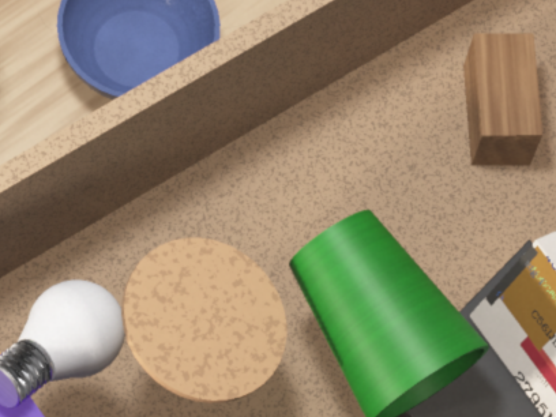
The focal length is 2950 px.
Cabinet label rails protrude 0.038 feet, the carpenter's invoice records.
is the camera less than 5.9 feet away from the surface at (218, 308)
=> yes
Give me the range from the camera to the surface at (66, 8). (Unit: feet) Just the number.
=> 5.3
